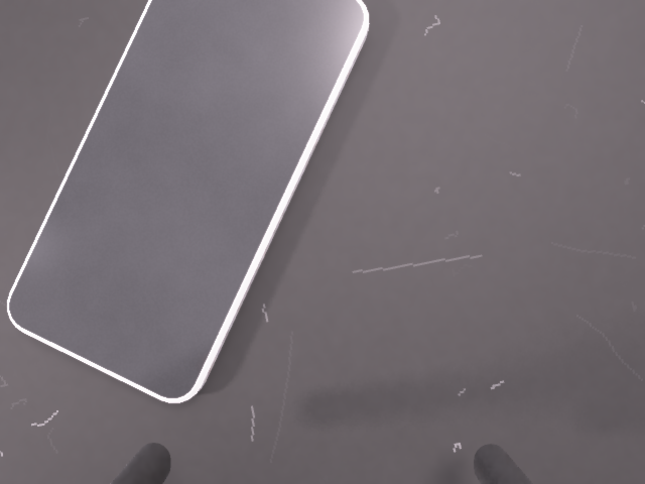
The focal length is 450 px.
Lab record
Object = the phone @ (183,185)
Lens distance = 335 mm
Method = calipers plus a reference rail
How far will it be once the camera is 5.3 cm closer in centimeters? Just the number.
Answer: 28.2
